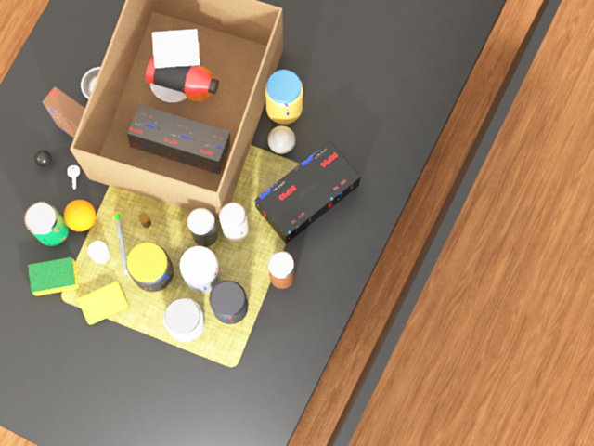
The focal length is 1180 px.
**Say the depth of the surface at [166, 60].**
Looks like 2.35 m.

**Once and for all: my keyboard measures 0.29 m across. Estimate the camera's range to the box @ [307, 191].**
I'd estimate 2.39 m.

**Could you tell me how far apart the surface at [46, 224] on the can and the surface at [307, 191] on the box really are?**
My estimate is 0.53 m.

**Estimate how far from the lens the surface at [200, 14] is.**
Estimated at 2.48 m.

